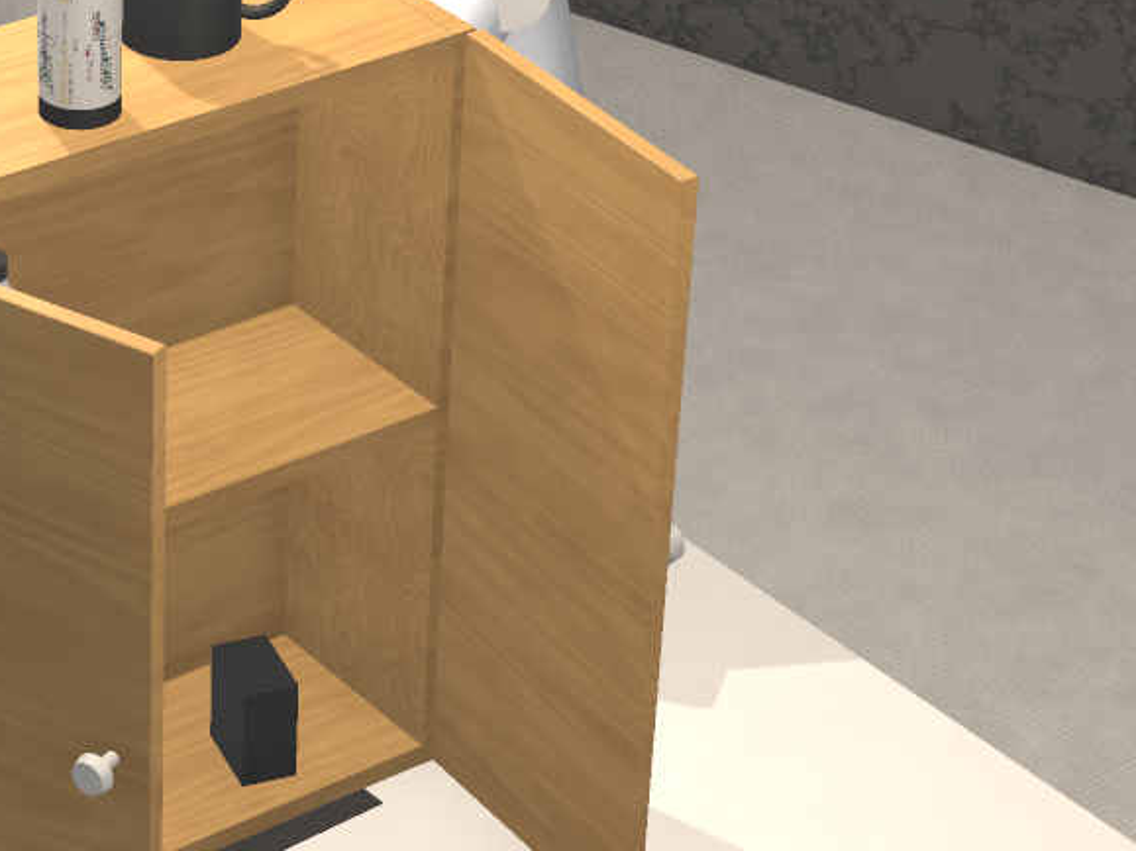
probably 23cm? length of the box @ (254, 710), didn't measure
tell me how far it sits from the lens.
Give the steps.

Actual size ≈ 10.8 cm
Edge pixels: (254, 638), (254, 783)
Apparent size = 783 - 638 = 145 px
Focal length ≈ 4250 px
Depth = focal length * actual size / apparent size = 4250 * 10.8 / 145 = 316.6 cm
